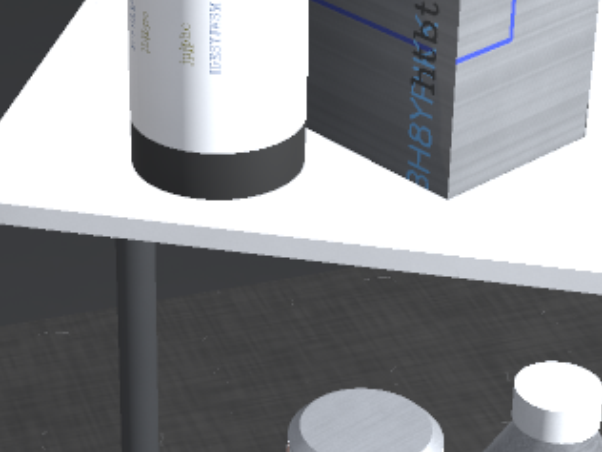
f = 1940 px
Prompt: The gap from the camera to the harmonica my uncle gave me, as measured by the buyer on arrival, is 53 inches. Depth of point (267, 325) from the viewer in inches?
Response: 39 inches, roughly.

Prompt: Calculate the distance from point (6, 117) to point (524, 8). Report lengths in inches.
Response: Straight line: 6 inches.

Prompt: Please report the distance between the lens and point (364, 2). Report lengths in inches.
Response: 22 inches from the camera.

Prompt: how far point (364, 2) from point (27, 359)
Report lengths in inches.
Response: Estimated: 17 inches.

